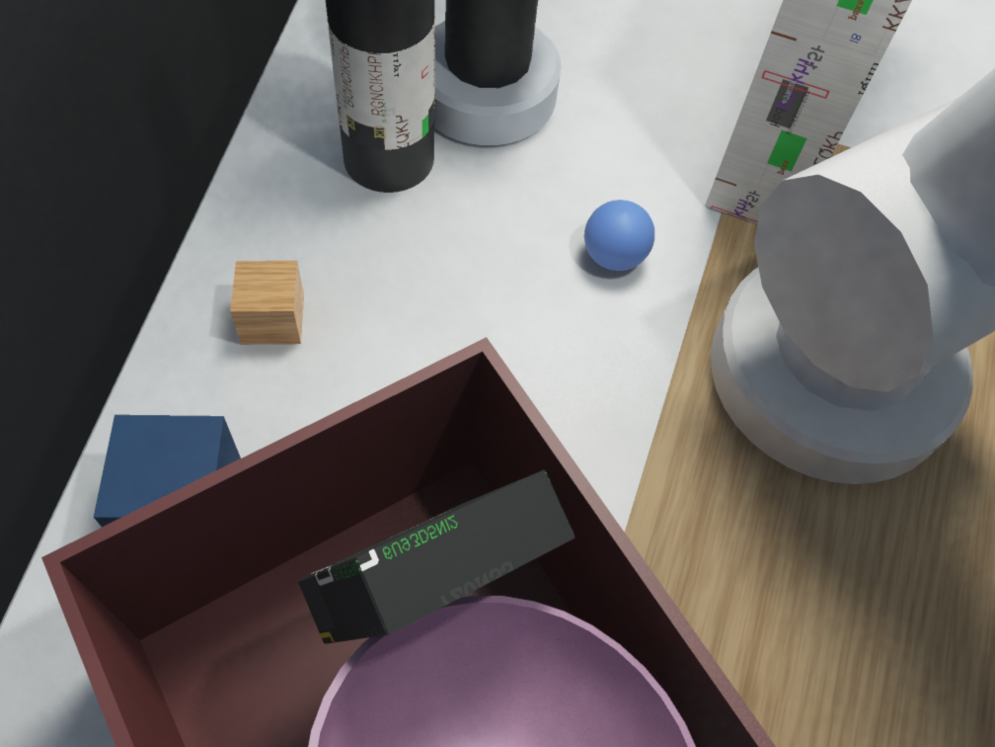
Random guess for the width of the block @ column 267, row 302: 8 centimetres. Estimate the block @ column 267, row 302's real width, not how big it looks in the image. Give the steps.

Depth ~ 53.5 cm
Endpoints: (231, 302), (303, 302)
Span in the image = 303 - 231 = 72 px
Focal length ~ 960 px
True span = depth * span in the image / focal length = 53.5 * 72 / 960 = 4.0 cm
